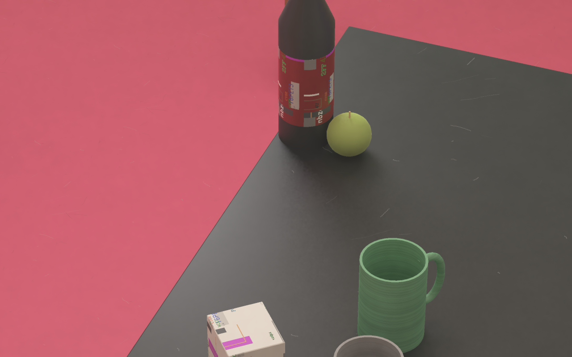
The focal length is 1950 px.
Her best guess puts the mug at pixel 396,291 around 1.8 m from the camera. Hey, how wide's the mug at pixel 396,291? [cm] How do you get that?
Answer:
Distance from the camera ≈ 232.0 cm
Edge pixels: (358, 279), (426, 304)
Size in pixels = √((426 − 358)² + (304 − 279)²) = 72 px
Actual size = distance from the camera × size in pixels / focal length = 232.0 × 72 / 1950 = 8.6 cm
